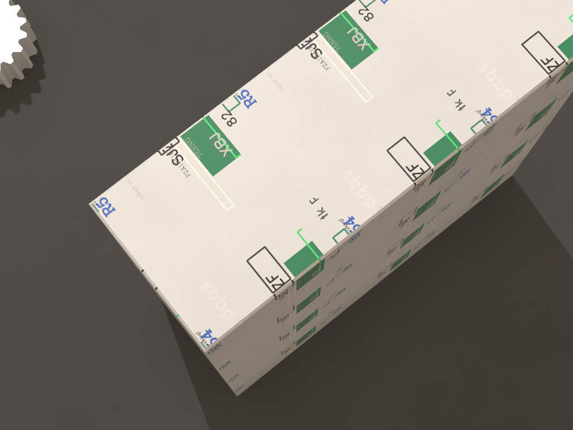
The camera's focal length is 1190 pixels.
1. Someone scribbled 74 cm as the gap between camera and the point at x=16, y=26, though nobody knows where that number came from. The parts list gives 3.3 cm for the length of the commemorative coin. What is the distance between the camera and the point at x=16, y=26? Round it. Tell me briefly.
About 56 cm.
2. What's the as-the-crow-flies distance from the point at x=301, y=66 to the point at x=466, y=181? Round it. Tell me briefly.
Roughly 11 cm.
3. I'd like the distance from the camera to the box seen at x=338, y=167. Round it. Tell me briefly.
Roughly 36 cm from the viewpoint.
